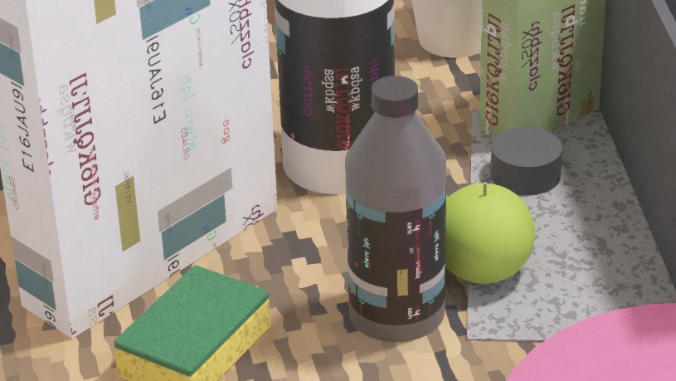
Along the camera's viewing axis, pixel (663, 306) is 1.29 meters out.
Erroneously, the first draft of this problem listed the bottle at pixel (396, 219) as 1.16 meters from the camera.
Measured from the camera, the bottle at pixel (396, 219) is 1.24 meters away.
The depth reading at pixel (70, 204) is 1.26 meters.
